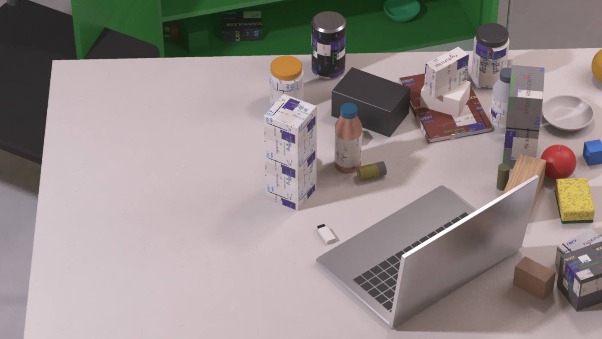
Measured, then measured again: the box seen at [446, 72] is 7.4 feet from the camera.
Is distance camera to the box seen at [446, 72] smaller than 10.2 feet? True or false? true
